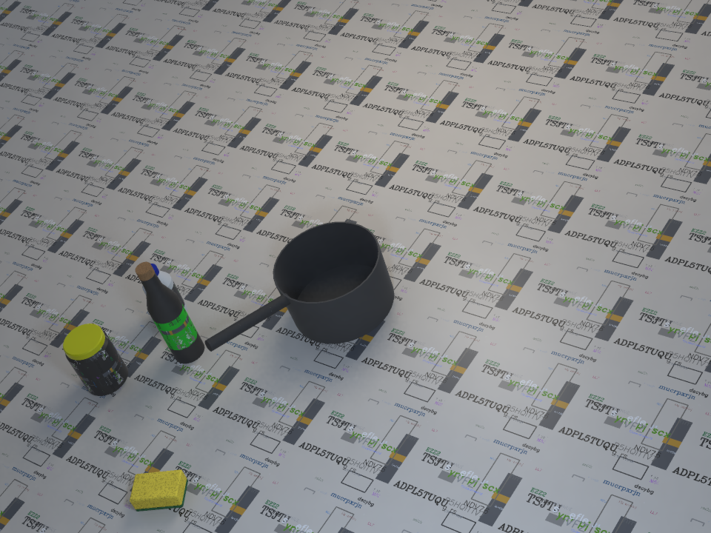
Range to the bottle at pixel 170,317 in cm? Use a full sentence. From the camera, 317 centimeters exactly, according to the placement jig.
The bottle at pixel 170,317 has a depth from the camera of 317 centimeters.

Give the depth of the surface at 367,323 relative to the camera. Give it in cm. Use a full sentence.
The surface at 367,323 has a depth from the camera of 317 centimeters.

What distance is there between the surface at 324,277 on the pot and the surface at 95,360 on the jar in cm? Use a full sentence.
The straight-line distance between the surface at 324,277 on the pot and the surface at 95,360 on the jar is 59 centimeters.

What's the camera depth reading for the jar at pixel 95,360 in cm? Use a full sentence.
Relative to the camera, the jar at pixel 95,360 sits at a depth of 319 centimeters.

